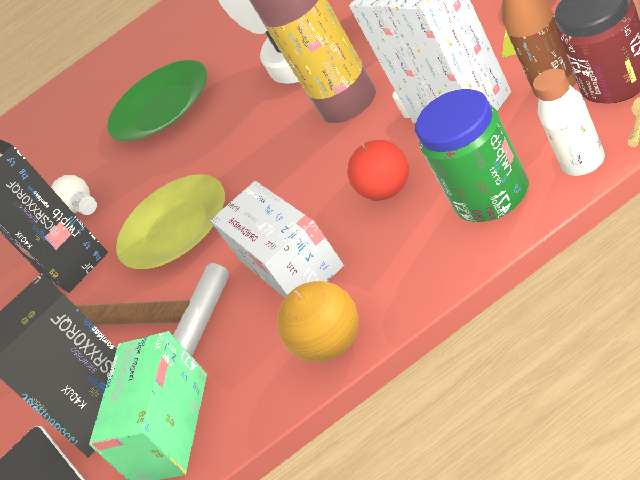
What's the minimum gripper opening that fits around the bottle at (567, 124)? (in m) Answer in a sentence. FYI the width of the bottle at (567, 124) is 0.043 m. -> The answer is 0.043 m.
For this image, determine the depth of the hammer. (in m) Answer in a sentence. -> It's 1.145 m away.
